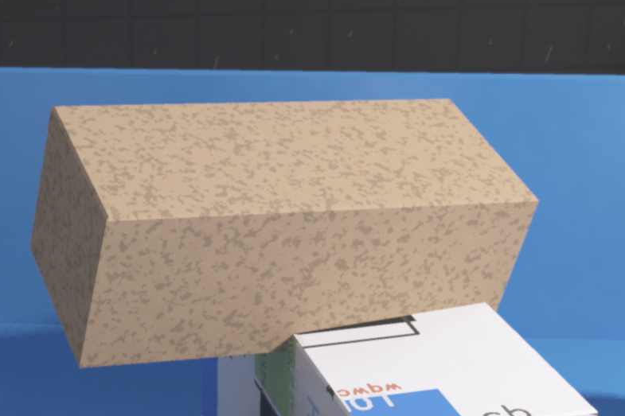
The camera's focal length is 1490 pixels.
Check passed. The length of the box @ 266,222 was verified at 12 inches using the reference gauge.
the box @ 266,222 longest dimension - 12 inches
